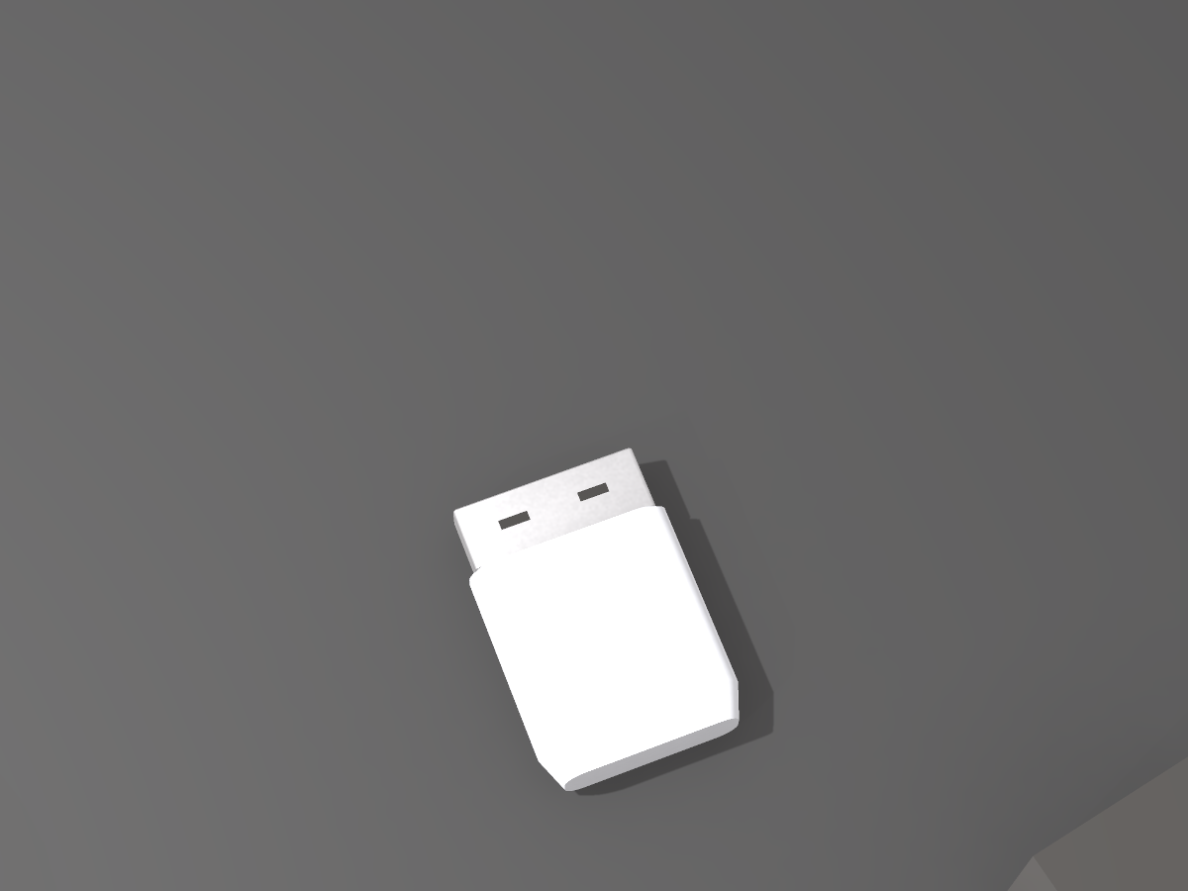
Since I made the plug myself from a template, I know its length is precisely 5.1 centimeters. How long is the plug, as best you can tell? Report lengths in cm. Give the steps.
Actual size: about 5.1 cm (as stated)
Answer: 5.1 cm
